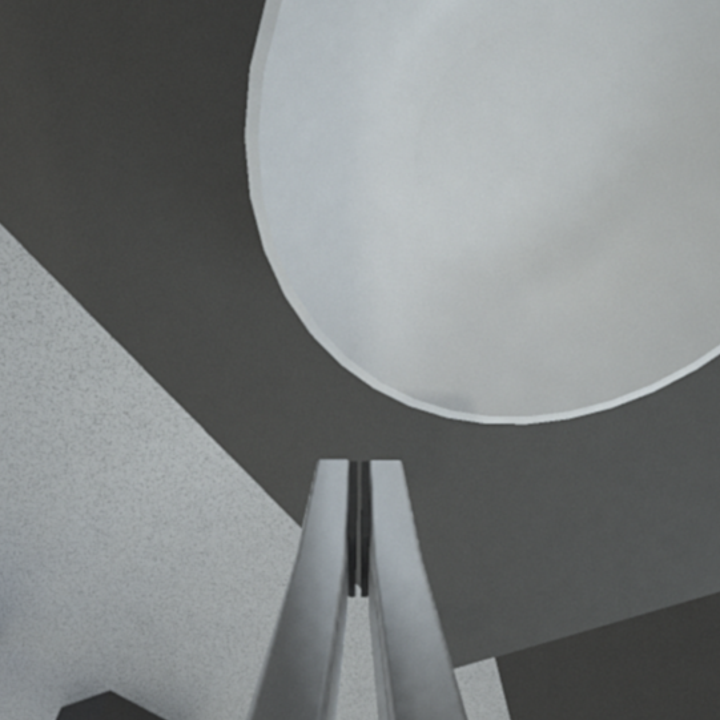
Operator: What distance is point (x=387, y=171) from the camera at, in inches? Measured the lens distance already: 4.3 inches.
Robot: 4.3 inches
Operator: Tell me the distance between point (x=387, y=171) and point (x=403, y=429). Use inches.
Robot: 3.2 inches
